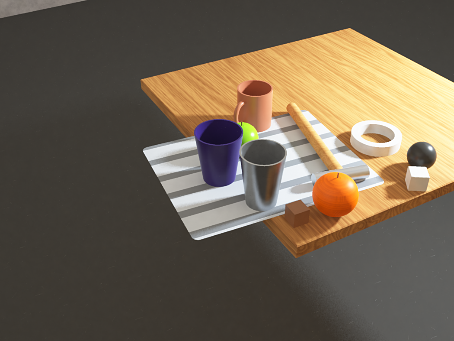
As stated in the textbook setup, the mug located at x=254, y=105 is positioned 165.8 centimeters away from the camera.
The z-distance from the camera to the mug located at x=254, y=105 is 165.8 centimeters.
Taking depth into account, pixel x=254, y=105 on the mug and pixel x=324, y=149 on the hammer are 24.7 centimeters apart.
